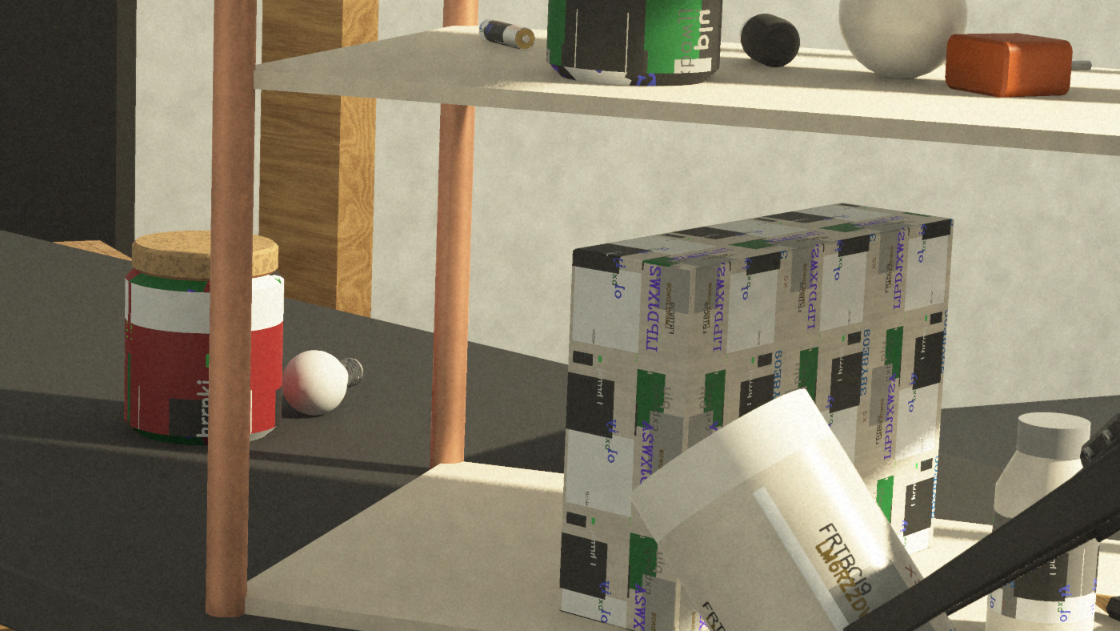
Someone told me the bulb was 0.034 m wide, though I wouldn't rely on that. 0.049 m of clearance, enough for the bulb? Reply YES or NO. YES.
